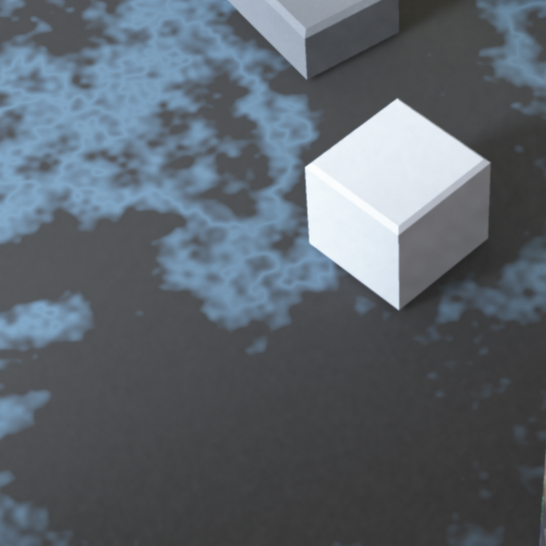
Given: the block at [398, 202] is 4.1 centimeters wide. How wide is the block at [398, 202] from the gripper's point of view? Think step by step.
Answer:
Physical size ≈ 4.1 cm (from the question)
Answer: 4.1 cm
